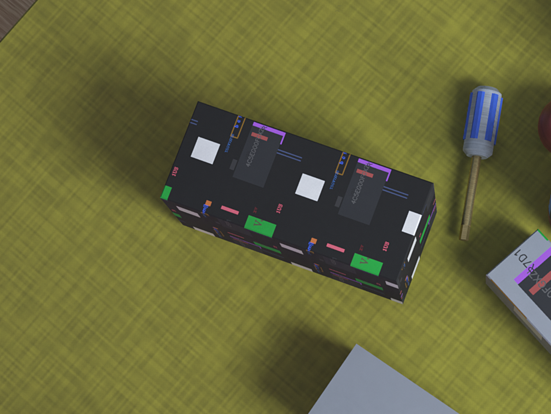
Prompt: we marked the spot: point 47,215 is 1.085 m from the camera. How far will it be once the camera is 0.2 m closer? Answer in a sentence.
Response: It works out to 0.885 m.

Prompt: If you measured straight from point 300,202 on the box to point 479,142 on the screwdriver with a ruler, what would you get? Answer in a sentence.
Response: It comes to 0.124 m.

